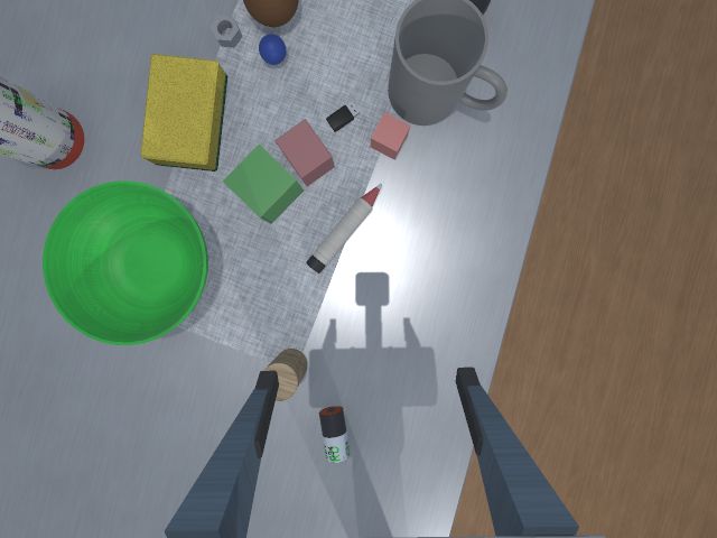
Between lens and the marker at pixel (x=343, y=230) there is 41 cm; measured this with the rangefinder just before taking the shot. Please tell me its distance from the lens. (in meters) 0.41m
